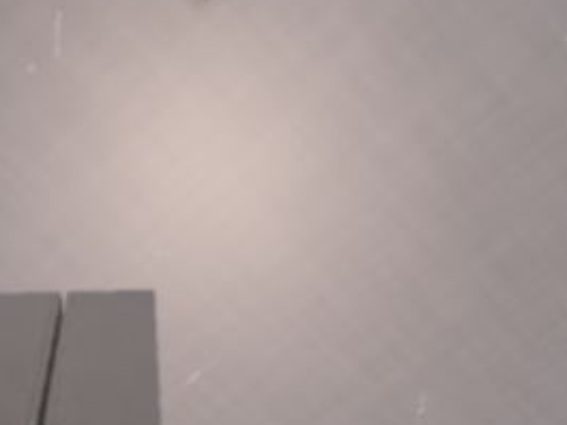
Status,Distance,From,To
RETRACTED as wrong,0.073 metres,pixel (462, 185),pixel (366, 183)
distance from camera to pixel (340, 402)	0.3 metres
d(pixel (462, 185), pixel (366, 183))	0.033 metres
